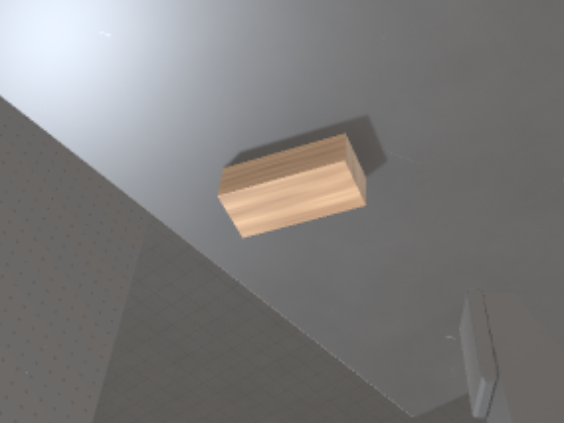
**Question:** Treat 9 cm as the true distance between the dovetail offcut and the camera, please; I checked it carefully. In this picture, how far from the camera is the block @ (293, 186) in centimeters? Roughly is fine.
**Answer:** 37 cm

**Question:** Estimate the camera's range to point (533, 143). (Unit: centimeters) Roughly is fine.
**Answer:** 37 cm

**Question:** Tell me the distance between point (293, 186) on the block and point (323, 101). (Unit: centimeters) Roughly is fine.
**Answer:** 4 cm

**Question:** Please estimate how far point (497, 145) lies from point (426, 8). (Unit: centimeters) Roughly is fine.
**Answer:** 7 cm

